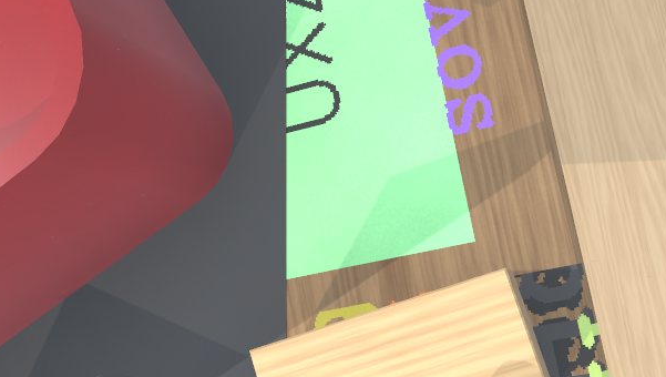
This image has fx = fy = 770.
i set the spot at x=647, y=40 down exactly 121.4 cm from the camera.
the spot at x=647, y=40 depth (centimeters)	121.4
